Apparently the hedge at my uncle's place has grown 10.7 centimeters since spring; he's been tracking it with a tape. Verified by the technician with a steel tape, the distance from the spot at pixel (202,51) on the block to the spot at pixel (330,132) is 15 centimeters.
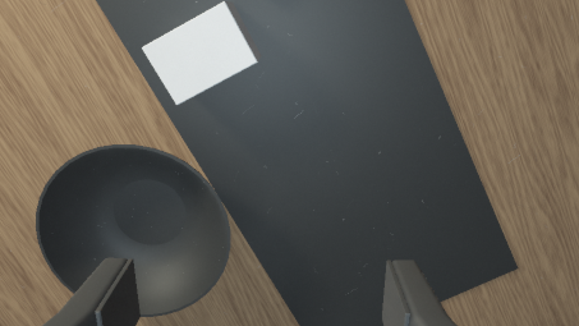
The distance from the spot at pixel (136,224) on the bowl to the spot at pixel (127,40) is 18.9 centimeters.
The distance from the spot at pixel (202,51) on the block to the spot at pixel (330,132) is 15 centimeters.
